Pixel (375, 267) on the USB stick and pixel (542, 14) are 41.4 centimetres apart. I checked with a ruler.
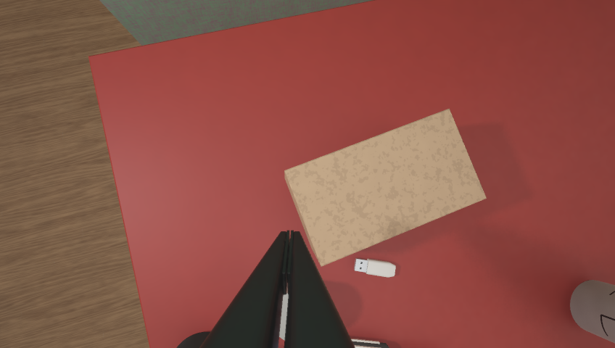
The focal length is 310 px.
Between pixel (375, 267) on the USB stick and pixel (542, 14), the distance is 41.4 centimetres.
